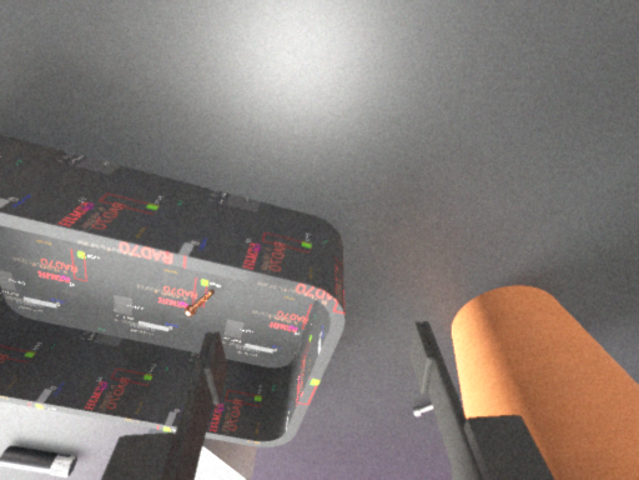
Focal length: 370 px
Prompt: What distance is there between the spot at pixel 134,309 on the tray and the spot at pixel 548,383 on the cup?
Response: Around 19 cm

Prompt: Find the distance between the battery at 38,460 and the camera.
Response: Around 29 cm

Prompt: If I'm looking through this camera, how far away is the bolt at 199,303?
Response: Around 19 cm

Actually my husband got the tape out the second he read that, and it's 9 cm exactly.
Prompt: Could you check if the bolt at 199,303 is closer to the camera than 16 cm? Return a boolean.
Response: True

